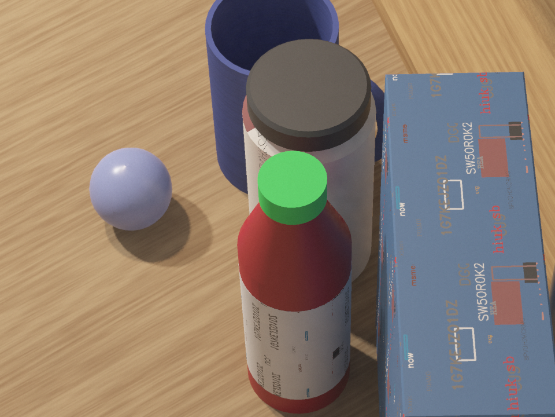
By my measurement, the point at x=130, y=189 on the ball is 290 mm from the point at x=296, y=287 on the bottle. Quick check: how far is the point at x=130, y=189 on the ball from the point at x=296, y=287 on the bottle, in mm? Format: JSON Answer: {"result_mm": 290}
